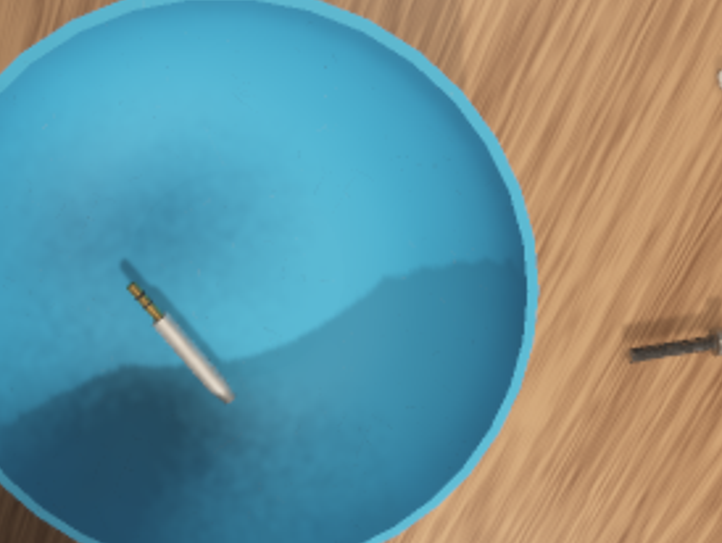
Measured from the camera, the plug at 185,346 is 0.29m away.
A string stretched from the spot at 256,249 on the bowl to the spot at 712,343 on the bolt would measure 0.15m.
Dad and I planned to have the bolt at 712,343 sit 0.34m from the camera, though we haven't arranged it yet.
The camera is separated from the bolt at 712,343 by 0.31m.
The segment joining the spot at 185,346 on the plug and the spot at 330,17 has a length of 0.11m.
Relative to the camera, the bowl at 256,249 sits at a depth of 0.29m.
